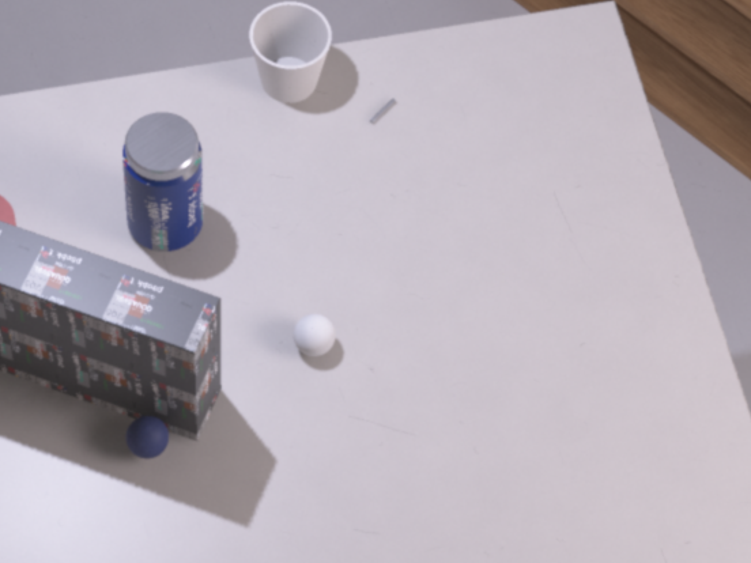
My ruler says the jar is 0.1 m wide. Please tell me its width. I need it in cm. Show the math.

True span ~ 10.0 cm (your figure)
So the width is 10.0 cm.
